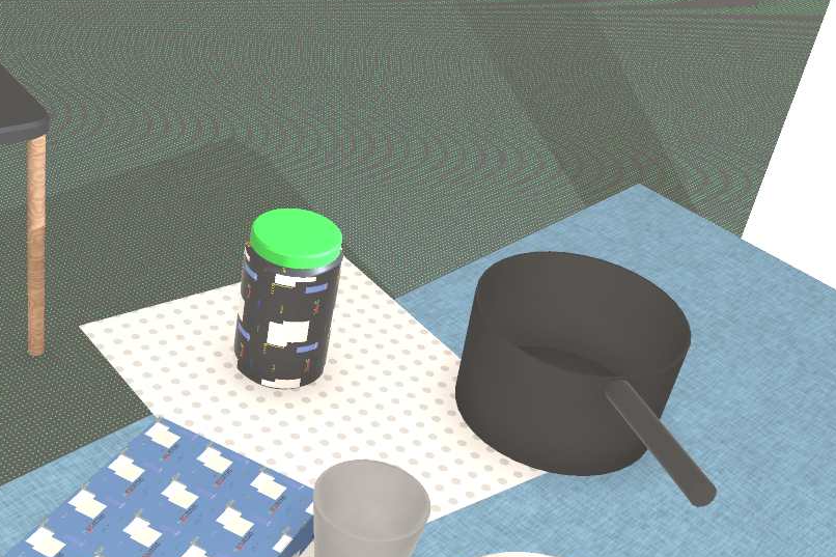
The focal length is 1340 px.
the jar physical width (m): 0.09
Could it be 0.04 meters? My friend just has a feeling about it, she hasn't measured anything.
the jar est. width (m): 0.09
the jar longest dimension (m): 0.17
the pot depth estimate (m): 1.35
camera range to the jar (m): 1.19
